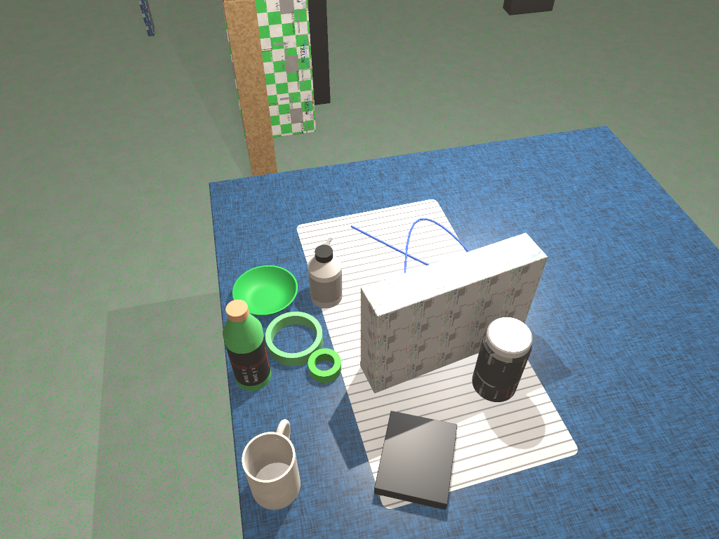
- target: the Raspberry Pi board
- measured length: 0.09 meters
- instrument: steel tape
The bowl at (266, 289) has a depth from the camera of 1.05 meters.
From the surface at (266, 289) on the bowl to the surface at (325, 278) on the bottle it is 0.14 meters.
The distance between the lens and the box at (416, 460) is 0.82 meters.
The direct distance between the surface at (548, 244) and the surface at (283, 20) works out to 1.79 meters.
